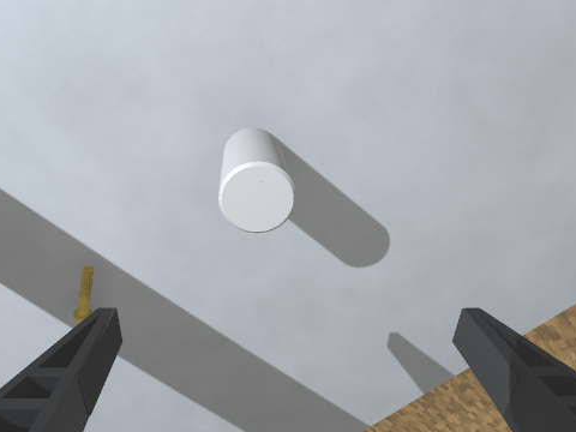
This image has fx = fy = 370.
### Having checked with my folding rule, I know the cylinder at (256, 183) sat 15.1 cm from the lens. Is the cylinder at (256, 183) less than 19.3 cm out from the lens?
Yes.

